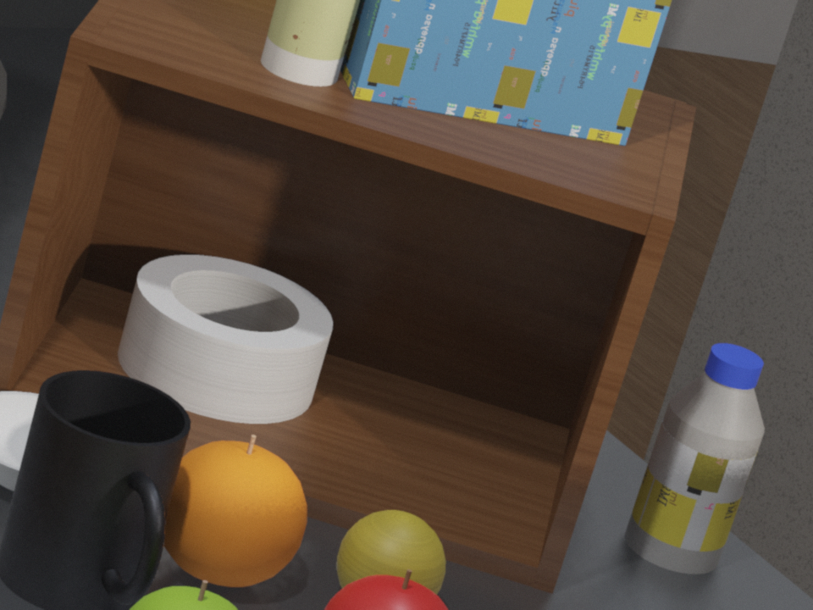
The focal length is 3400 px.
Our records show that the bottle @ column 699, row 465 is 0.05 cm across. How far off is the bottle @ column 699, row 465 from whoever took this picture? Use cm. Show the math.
0.05 cm can't be right, so I'll go by the picture.
Actual span ≈ 5.5 cm
Edge pixels: (655, 441), (749, 473)
Span in the image = √((749 - 655)² + (473 - 441)²) = 99 px
Depth = focal length · actual span / span in the image = 3400 · 5.5 / 99 = 188.9 cm
